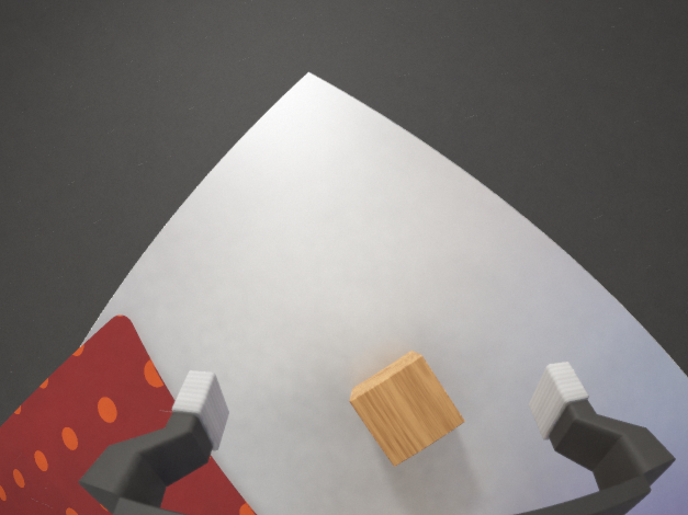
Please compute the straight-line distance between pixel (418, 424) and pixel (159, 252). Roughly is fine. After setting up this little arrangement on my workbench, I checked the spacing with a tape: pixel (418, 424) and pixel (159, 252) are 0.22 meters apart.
0.22 meters
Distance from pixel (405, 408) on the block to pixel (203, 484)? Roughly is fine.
0.17 meters
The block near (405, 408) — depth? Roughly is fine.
0.18 meters
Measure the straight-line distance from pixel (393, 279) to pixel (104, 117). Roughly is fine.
1.46 meters
